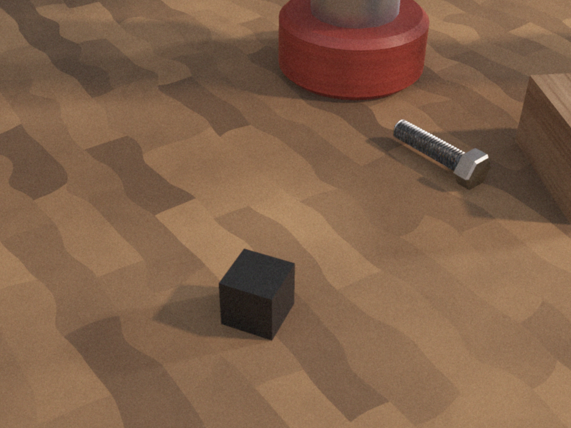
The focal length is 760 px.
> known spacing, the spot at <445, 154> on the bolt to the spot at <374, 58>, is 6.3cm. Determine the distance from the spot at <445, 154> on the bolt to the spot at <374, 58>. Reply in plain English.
6.3cm
